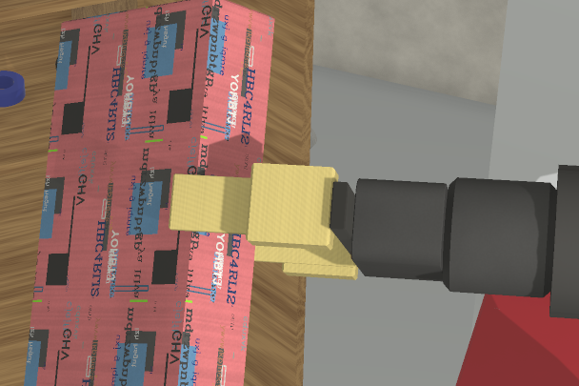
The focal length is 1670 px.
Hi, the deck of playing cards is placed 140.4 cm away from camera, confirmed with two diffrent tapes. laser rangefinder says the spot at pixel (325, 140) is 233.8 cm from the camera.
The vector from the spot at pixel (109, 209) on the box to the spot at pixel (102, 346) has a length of 4.8 cm.
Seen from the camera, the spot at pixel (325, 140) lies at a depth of 233.8 cm.
